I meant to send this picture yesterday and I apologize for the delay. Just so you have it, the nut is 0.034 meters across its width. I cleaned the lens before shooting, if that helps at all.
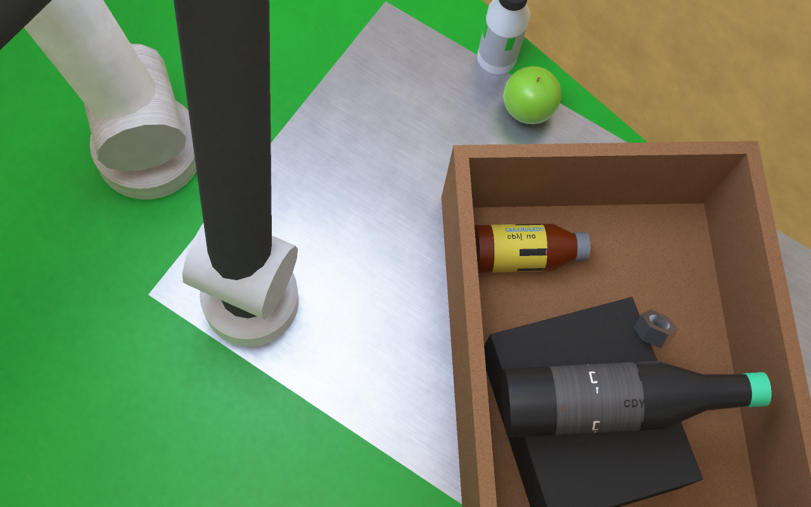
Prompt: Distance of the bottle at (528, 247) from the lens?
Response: approximately 0.91 meters

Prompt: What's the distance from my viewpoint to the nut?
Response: approximately 0.84 meters

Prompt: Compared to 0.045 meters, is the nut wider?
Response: no

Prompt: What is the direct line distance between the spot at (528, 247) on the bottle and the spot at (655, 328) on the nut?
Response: approximately 0.145 meters

